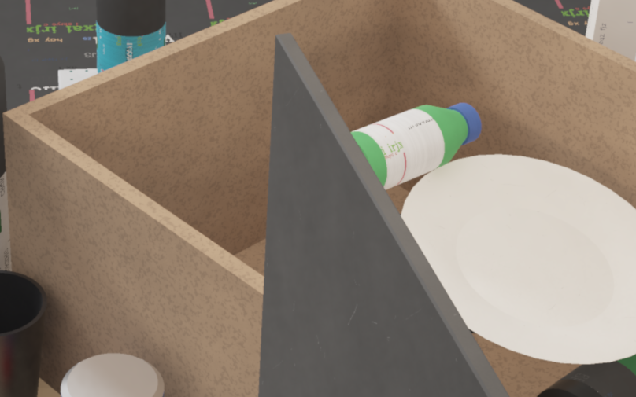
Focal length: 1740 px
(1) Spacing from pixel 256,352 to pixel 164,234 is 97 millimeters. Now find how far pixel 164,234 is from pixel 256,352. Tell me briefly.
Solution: From what you told me, 97 millimeters.
